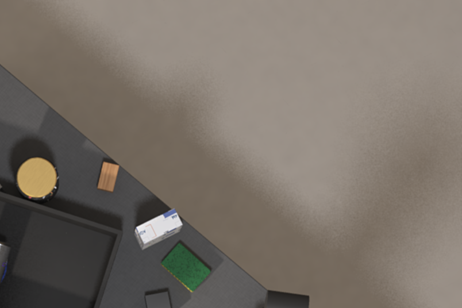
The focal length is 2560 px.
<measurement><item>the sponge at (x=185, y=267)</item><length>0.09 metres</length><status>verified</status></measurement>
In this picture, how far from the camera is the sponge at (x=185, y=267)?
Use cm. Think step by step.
True size ~ 9.0 cm (given)
Edges: (169, 253), (201, 281)
Apparent size = sqrt((201 - 169)**2 + (281 - 253)**2) = 43 px
Depth = focal length * true size / apparent size = 2560 * 9.0 / 43 = 535.8 cm
